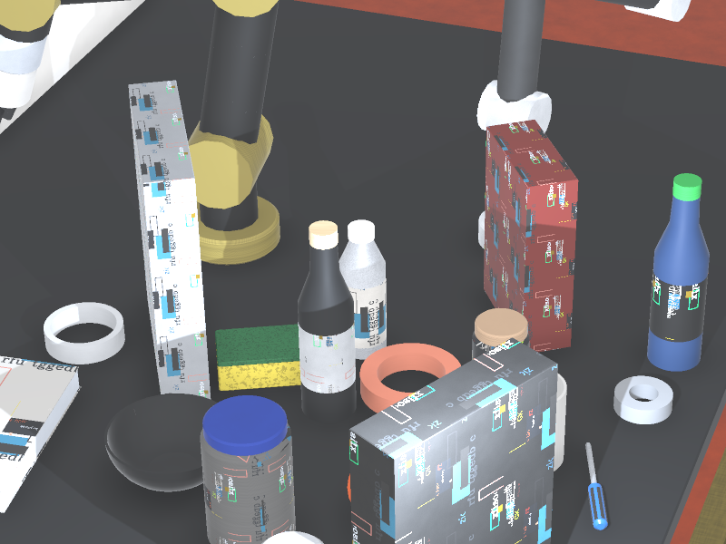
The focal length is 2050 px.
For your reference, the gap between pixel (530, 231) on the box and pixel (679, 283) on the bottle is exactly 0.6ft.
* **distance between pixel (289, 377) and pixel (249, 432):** 1.1ft
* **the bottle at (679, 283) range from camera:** 7.8ft
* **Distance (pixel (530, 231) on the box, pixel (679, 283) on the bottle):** 0.6ft
